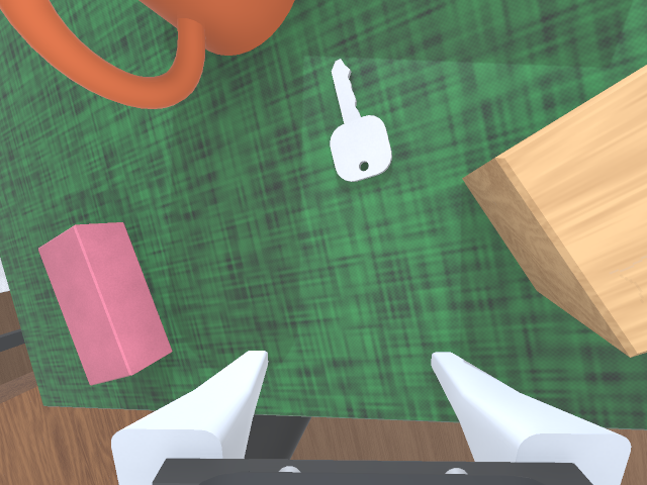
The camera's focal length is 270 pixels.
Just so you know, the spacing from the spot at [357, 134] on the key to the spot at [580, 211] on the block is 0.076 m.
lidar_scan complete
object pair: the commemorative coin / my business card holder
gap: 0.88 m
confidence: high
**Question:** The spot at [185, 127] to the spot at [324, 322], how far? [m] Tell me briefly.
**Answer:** I get 0.12 m.

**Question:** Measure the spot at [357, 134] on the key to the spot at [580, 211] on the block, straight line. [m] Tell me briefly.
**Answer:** It comes to 0.076 m.

